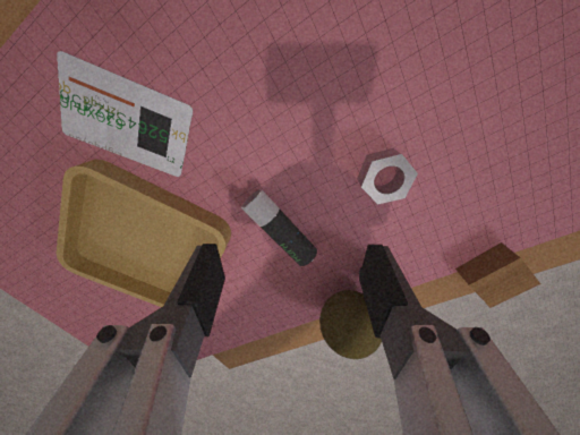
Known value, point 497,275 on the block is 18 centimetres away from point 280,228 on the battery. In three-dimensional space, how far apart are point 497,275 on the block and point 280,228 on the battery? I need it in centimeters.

18

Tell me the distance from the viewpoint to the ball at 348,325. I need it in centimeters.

19.2

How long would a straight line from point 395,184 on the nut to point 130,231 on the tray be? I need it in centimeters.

22.3

